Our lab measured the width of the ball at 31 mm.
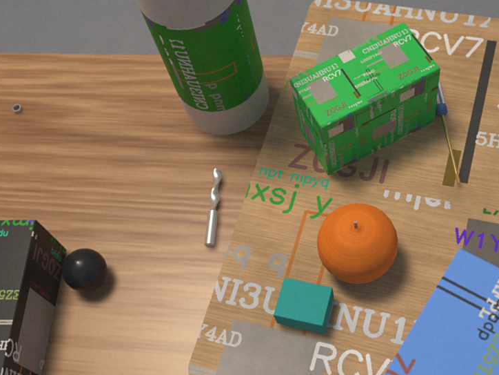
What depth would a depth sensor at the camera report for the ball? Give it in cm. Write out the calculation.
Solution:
Real size ≈ 3.1 cm (given)
Edges: (62, 270), (107, 270)
Apparent size = 107 − 62 = 45 px
Focal length ≈ 690 px
Depth = focal length × real size / apparent size = 690 × 3.1 / 45 = 47.5 cm
